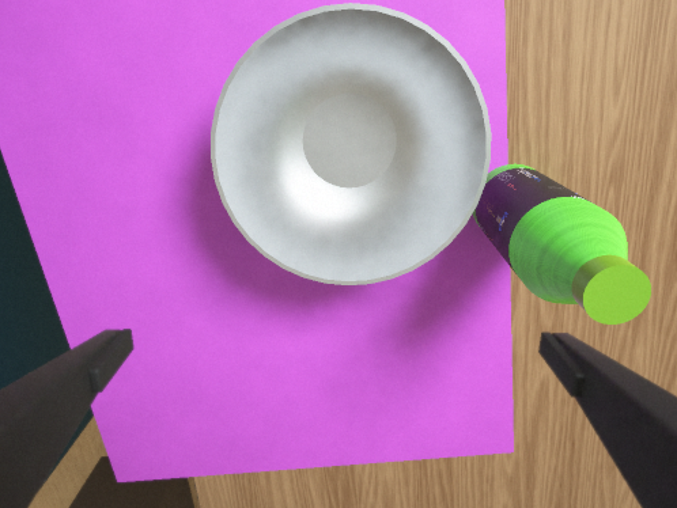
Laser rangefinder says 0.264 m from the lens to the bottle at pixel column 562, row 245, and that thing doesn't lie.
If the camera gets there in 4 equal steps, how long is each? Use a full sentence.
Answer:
That comes to 0.066 m.
